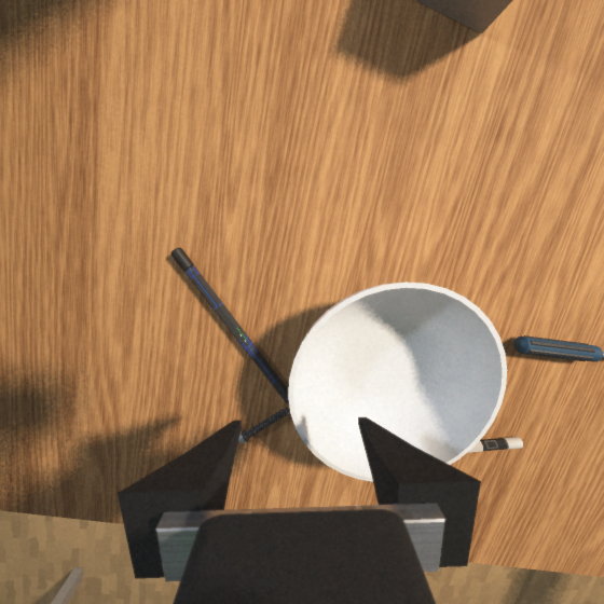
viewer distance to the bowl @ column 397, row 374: 20 cm
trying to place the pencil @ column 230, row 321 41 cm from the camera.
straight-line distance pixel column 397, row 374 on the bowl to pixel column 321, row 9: 24 cm
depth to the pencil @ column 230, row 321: 18 cm
